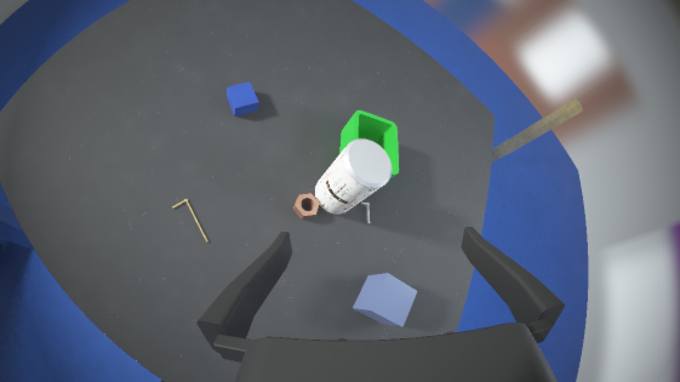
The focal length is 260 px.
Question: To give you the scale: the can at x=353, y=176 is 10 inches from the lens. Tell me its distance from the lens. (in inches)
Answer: 10 inches

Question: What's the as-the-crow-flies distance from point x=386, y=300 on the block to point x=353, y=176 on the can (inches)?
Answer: 6 inches

